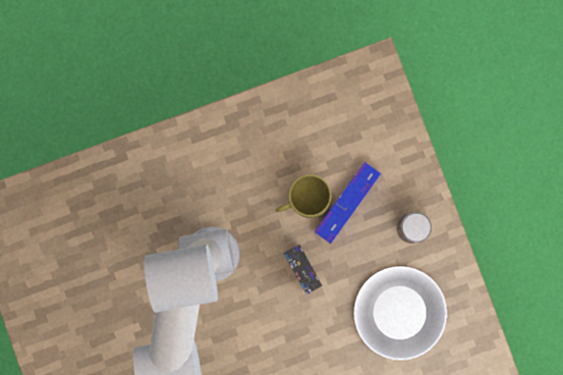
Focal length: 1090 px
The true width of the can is 0.07 m.
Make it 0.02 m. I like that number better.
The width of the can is 0.07 m.
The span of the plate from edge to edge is 0.2 m.
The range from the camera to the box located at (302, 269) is 2.27 m.
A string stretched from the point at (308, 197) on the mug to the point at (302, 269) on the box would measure 0.23 m.
